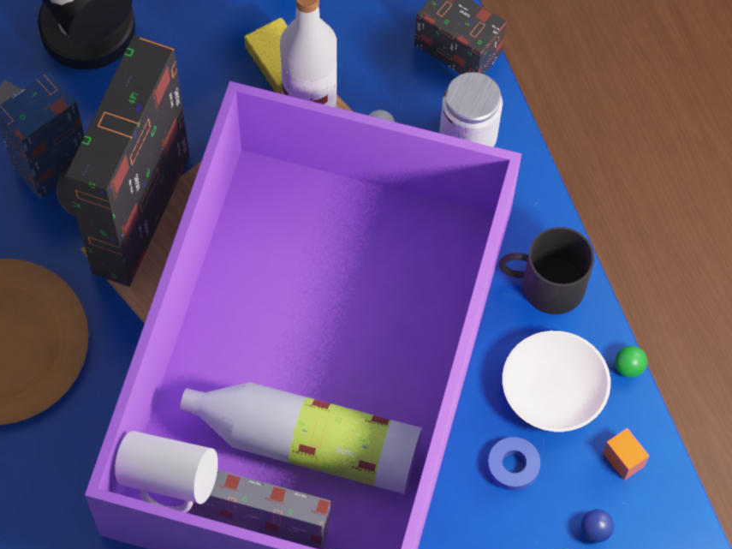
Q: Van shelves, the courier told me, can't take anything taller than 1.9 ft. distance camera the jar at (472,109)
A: 8.7 ft
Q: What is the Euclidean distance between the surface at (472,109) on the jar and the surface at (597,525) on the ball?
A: 1.9 ft
